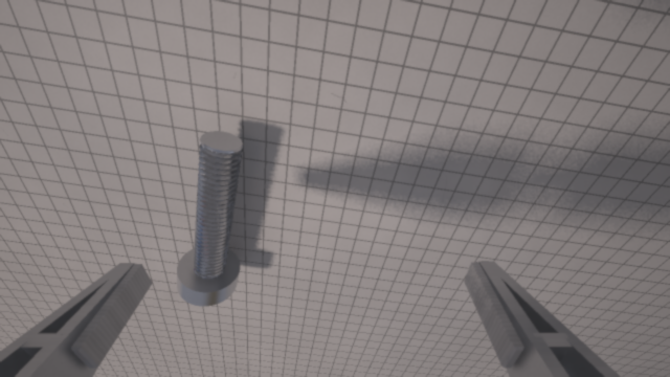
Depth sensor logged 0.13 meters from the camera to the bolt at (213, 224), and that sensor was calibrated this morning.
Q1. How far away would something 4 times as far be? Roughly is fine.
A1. 0.52 meters

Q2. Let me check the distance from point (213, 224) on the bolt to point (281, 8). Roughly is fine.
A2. Roughly 0.09 meters

